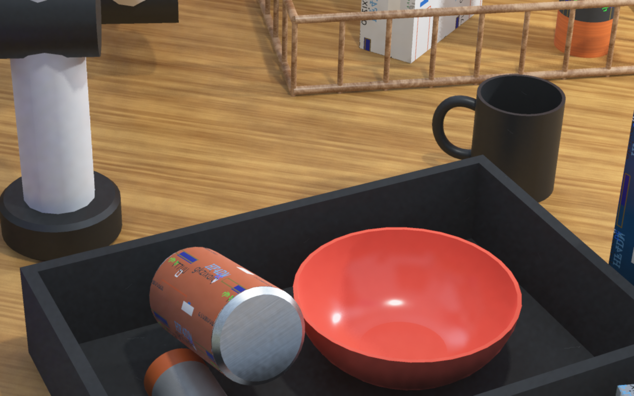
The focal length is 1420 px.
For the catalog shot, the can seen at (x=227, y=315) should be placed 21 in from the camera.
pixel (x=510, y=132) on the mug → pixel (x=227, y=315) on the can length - 14.9 in
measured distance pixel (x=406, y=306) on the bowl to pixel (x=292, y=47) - 14.3 in
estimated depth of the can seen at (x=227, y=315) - 35.4 in
